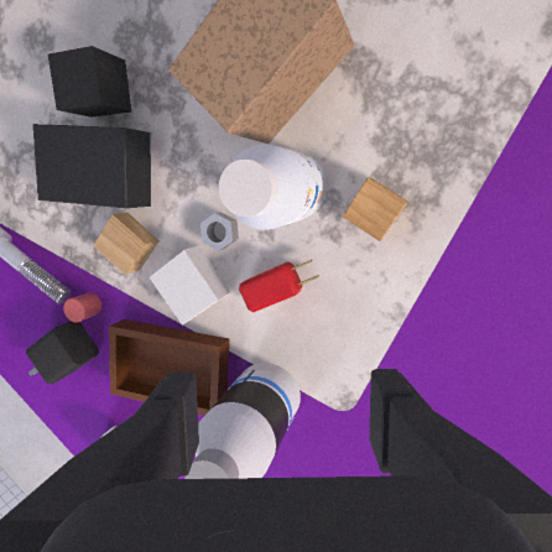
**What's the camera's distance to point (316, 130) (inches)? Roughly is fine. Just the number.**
13

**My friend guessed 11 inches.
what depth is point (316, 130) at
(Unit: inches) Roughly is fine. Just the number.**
13

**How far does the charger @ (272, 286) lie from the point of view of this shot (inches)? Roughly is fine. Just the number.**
13

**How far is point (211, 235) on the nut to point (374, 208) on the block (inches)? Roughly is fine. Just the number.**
5

